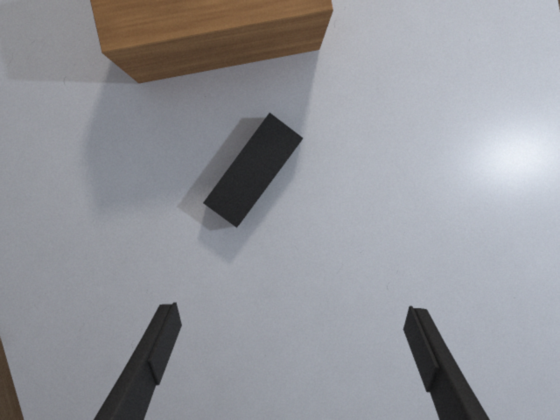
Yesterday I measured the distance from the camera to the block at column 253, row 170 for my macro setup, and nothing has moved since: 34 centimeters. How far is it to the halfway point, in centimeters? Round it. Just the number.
17
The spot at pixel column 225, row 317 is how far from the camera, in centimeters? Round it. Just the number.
37
